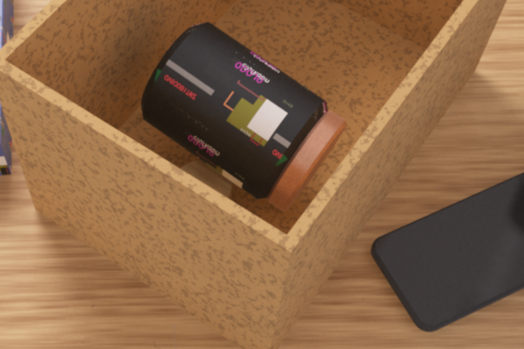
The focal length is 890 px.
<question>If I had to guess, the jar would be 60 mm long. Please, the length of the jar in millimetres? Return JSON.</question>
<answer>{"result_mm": 122}</answer>
